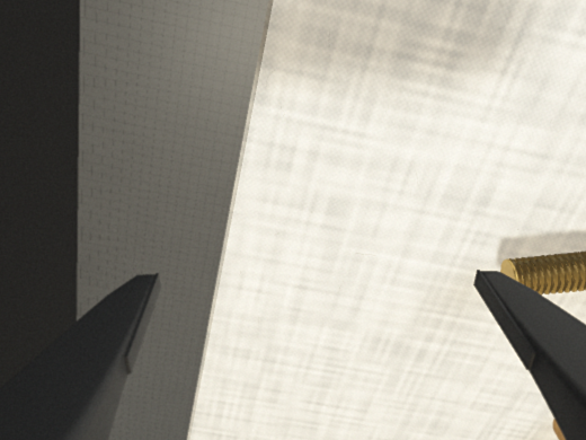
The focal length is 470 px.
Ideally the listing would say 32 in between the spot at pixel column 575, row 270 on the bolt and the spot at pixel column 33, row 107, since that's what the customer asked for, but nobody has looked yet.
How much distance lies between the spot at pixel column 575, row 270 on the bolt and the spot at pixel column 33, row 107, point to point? The distance is about 27.8 in.
